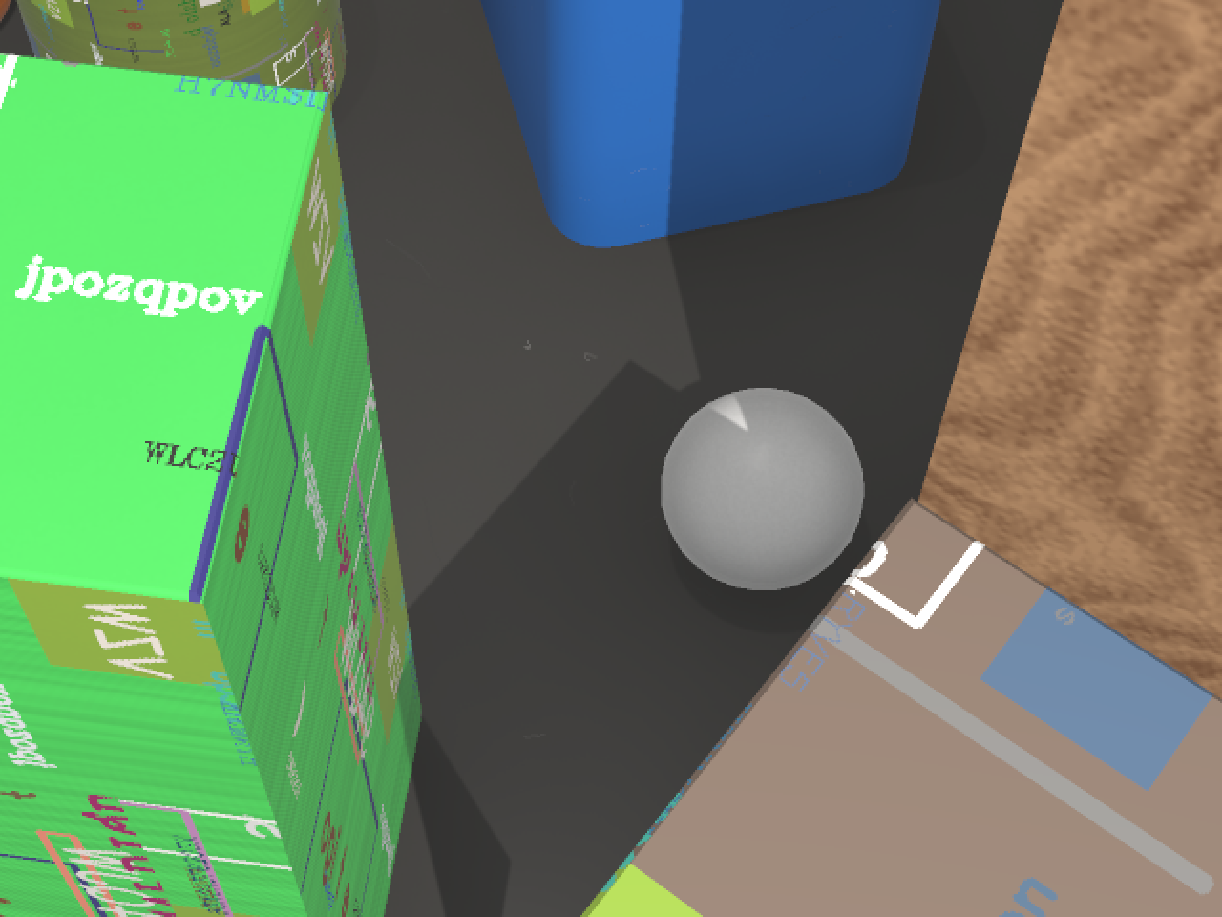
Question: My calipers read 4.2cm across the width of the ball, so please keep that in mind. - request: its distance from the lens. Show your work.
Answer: Actual size = 4.2 cm (your figure)
Endpoints: (691, 418), (834, 561)
Apparent size = √((834 − 691)² + (561 − 418)²) = 202 px
Focal length ≈ 2240 px
Distance = focal length × actual size ÷ apparent size = 2240 × 4.2 ÷ 202 = 46.6 cm
